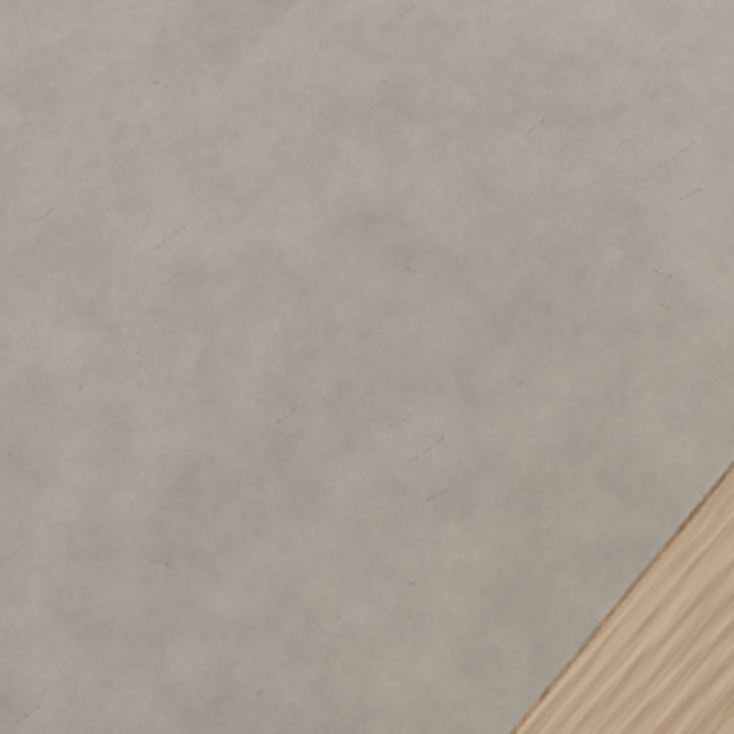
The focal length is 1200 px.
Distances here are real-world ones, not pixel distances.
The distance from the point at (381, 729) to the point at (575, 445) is 290 millimeters.
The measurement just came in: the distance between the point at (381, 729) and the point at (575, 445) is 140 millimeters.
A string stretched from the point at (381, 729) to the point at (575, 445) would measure 140 millimeters.
